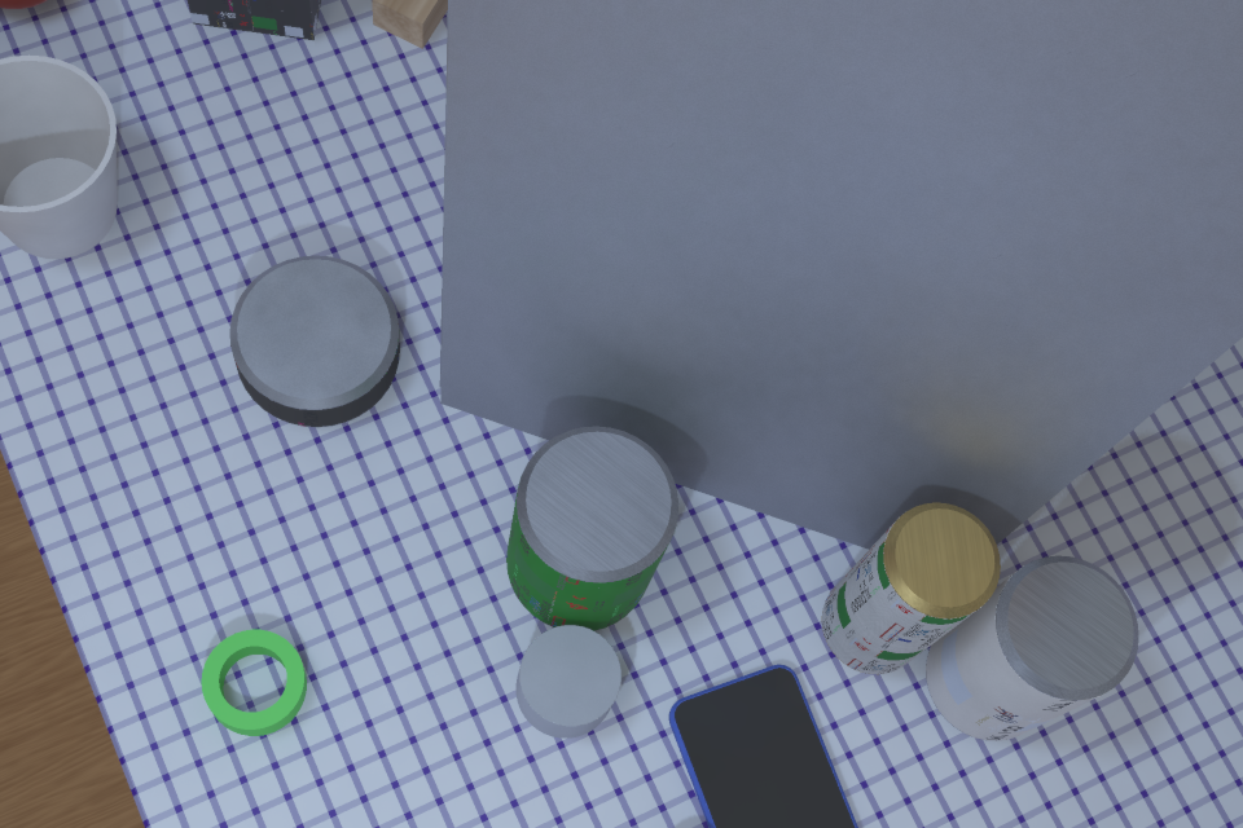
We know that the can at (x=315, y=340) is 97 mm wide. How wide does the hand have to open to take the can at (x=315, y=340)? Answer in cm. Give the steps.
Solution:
Actual size ≈ 9.7 cm (given)
So the width is 9.7 cm.
